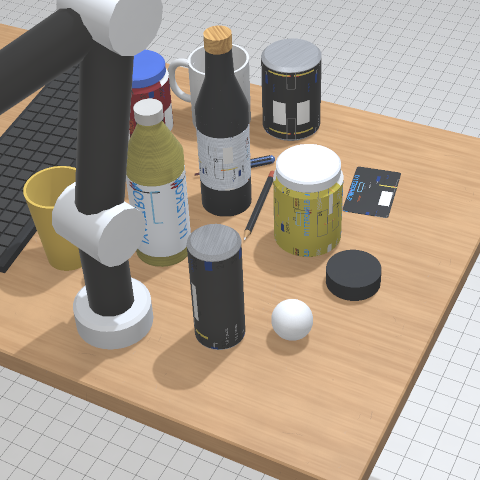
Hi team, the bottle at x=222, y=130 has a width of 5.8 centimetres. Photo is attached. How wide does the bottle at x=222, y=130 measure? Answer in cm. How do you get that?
True size = 5.8 cm (as stated)
No estimate is needed, so the answer is 5.8 cm.
